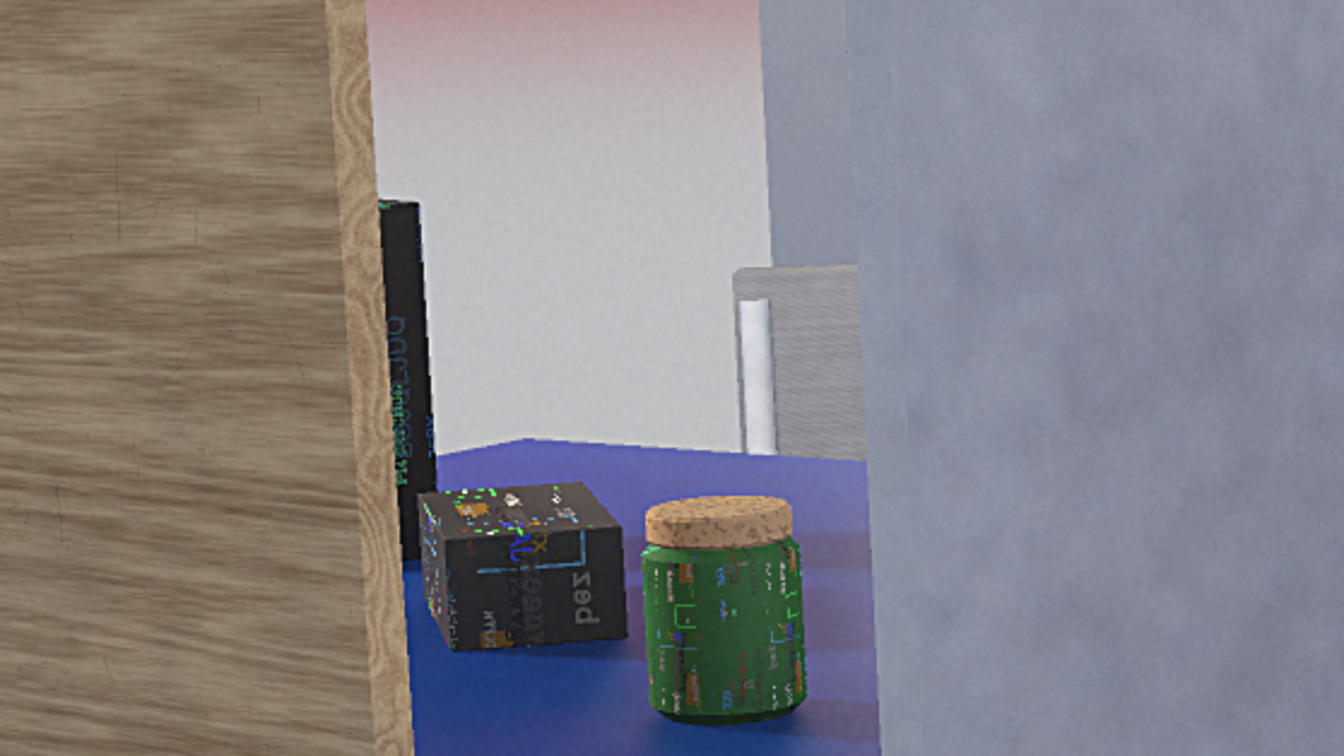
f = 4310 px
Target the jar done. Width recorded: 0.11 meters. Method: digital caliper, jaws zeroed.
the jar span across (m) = 0.11
